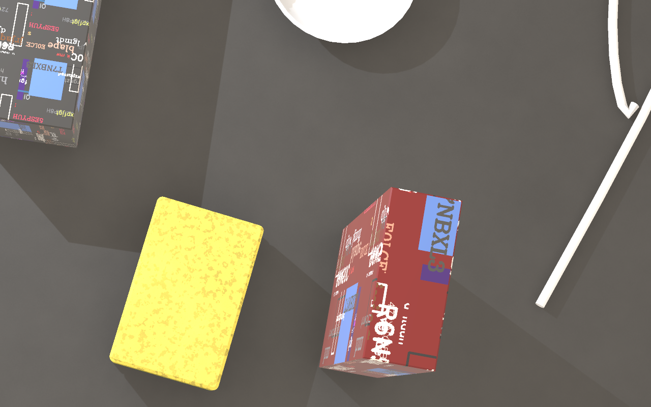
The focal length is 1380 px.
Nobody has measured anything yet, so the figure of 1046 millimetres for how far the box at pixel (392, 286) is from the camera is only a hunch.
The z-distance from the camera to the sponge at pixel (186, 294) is 894 millimetres.
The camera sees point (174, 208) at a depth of 901 millimetres.
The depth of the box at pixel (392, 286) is 754 millimetres.
